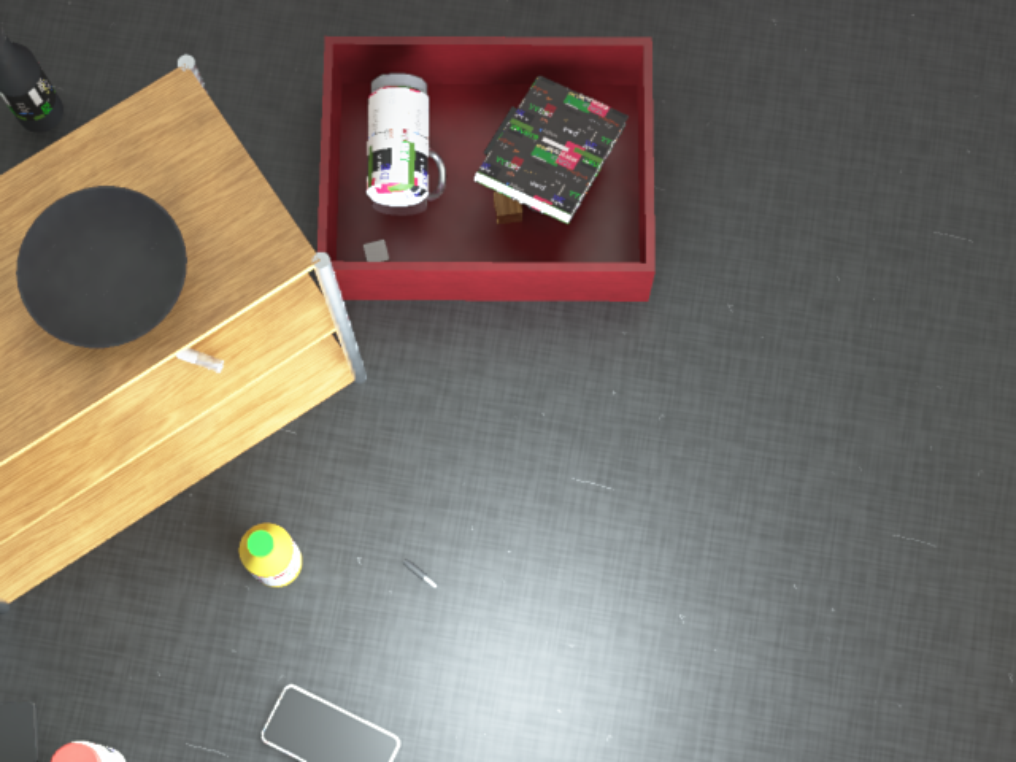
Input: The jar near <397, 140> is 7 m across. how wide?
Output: That 7 m doesn't fit this picture. I'd estimate 7 cm.
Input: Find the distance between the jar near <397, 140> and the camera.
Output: 214 cm
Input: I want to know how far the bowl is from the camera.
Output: 178 cm
